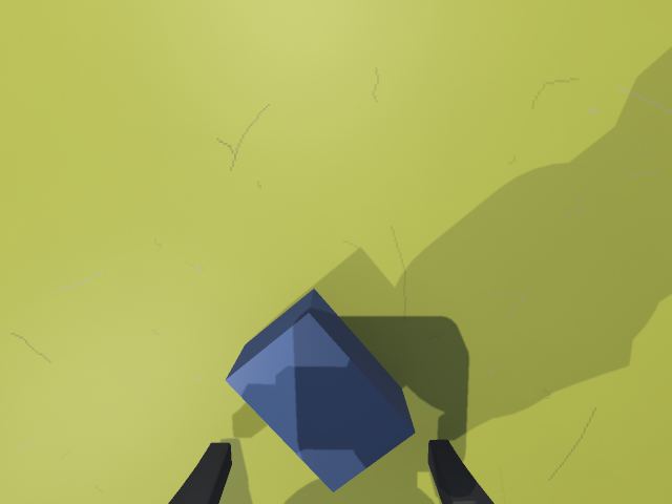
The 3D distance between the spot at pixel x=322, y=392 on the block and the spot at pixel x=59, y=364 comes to 9.8 cm.
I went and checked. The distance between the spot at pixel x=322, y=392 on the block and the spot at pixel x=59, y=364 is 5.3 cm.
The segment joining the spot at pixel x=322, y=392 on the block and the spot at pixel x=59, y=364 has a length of 5.3 cm.
